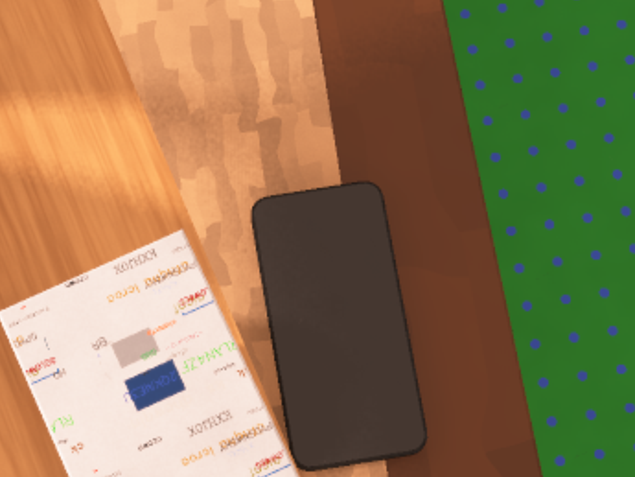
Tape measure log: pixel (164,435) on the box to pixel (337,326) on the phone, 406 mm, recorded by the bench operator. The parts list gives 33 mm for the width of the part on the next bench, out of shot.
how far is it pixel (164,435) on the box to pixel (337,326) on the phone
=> It comes to 406 mm.
